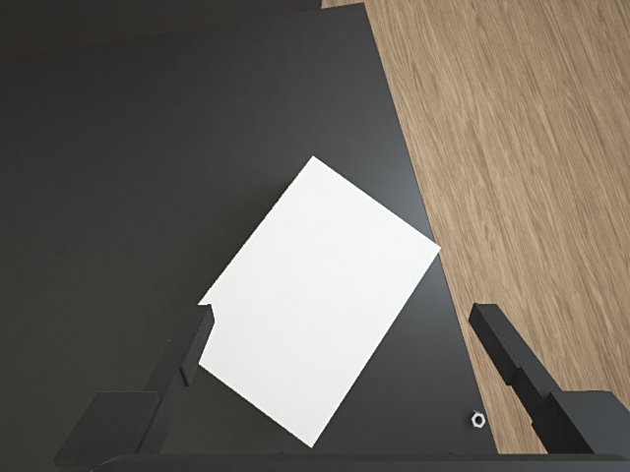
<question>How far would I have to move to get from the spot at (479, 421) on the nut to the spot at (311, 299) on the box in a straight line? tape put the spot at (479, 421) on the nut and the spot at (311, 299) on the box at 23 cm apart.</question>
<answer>23 cm</answer>
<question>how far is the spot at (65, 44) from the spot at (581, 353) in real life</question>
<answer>176.8 cm</answer>
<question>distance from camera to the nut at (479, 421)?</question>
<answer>31.6 cm</answer>
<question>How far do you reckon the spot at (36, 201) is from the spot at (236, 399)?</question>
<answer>29.3 cm</answer>
